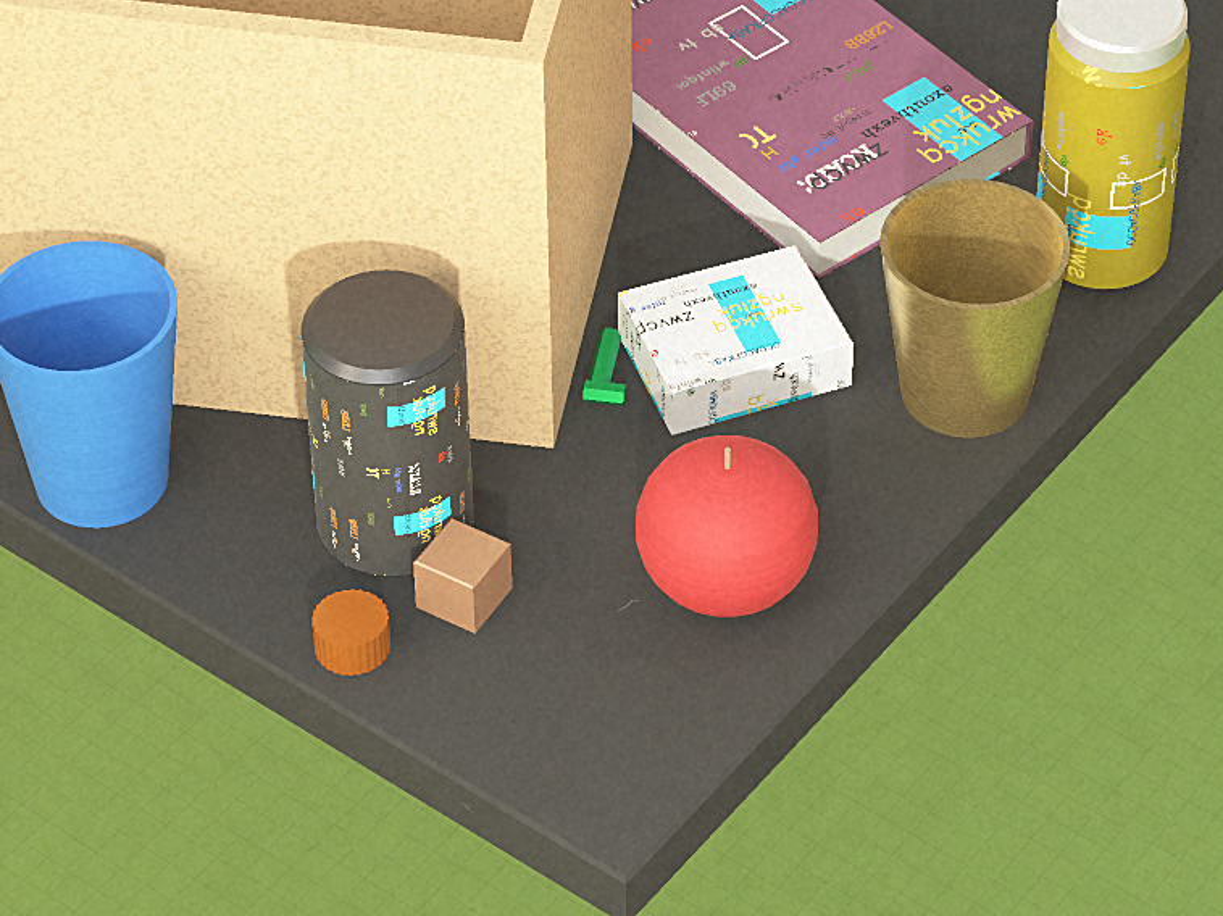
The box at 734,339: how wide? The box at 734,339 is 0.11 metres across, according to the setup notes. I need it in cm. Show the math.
Actual span: about 11.0 cm, as given
No estimate is needed, so the answer is 11.0 cm.
